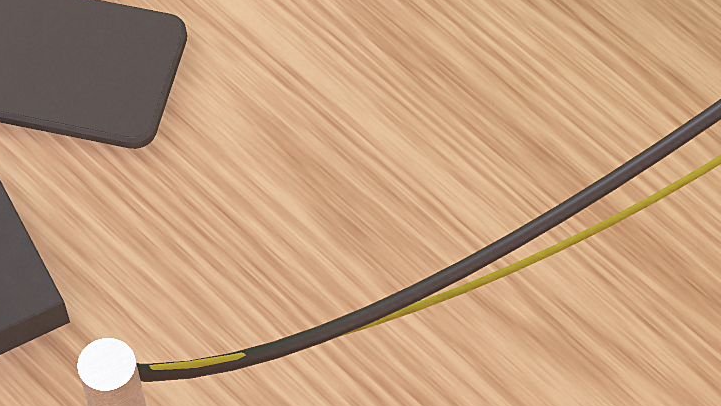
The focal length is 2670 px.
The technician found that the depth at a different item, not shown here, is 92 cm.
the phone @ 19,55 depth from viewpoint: 118 cm.
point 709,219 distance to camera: 114 cm.
